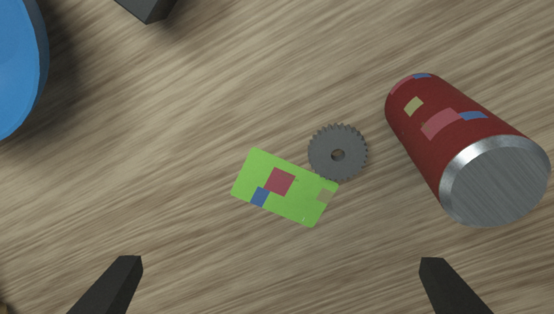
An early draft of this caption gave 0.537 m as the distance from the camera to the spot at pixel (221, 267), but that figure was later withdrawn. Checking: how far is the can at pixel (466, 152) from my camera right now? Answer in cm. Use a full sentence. In camera coordinates, the can at pixel (466, 152) has a depth of 17.7 centimeters.
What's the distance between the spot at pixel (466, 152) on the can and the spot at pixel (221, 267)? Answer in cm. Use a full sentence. From the spot at pixel (466, 152) on the can to the spot at pixel (221, 267) it is 27.9 centimeters.
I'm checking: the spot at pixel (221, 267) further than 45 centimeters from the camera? No
